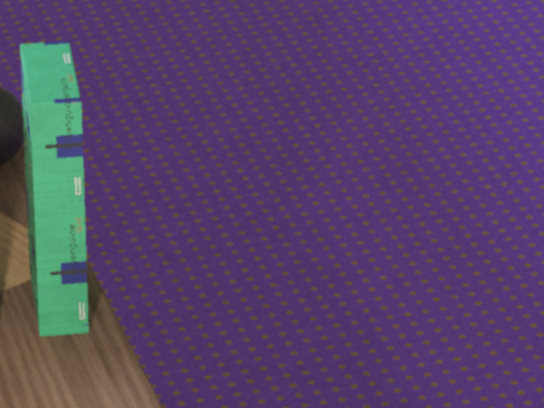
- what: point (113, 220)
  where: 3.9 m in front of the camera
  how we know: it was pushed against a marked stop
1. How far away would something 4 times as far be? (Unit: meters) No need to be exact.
15.6 m
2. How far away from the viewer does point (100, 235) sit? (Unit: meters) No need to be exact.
3.9 m
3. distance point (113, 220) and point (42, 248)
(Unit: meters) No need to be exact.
1.6 m
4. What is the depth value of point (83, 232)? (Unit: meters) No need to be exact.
2.2 m
